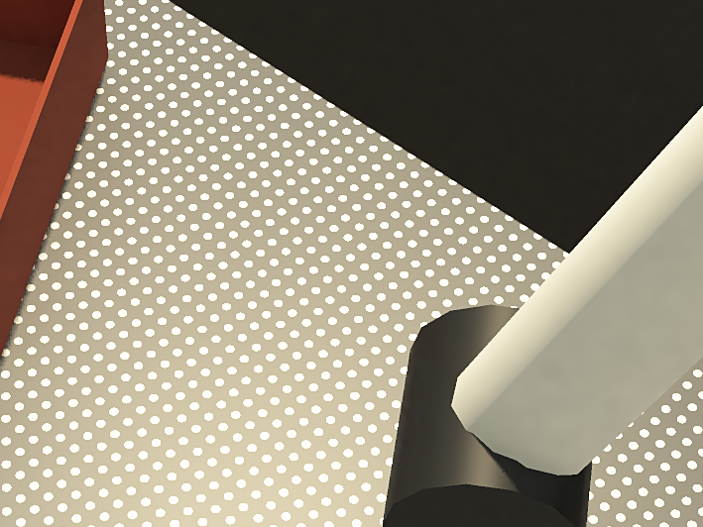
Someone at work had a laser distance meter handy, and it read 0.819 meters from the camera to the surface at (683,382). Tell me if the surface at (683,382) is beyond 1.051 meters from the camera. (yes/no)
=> No
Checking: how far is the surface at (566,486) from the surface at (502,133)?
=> It comes to 0.74 meters.
